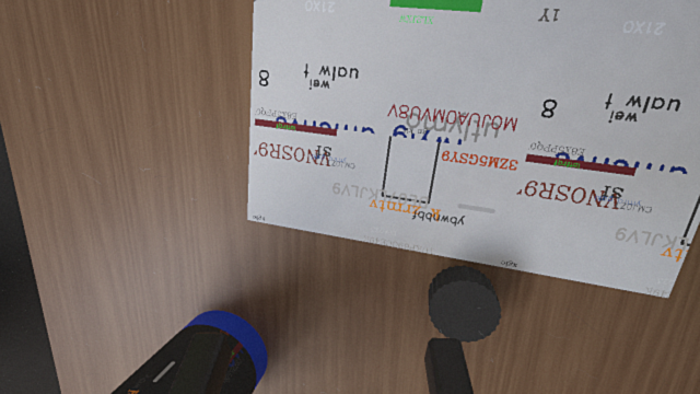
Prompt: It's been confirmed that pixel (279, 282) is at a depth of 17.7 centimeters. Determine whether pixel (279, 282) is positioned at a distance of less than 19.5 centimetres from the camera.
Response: yes

